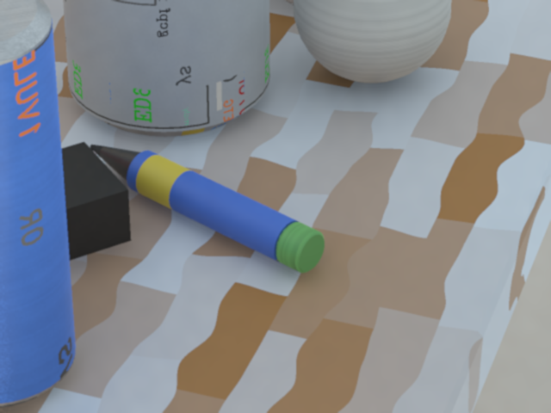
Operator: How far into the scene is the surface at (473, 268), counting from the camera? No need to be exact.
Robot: 31 inches
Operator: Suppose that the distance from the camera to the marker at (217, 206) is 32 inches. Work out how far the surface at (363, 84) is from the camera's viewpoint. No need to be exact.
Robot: 36 inches
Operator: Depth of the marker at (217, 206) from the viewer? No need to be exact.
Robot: 32 inches
